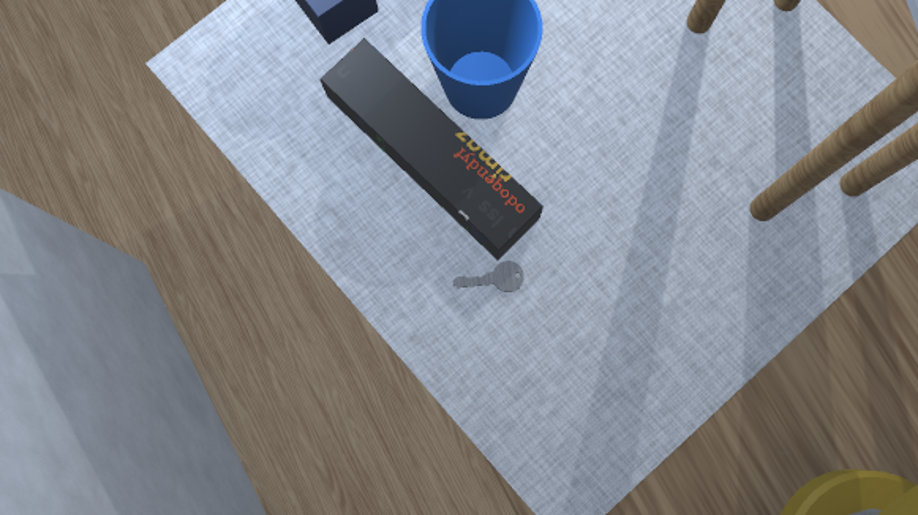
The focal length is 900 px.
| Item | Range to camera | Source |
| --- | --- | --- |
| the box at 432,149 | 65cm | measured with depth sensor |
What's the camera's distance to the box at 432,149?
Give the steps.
Depth = 65.0 cm (given)
Answer: 65.0 cm
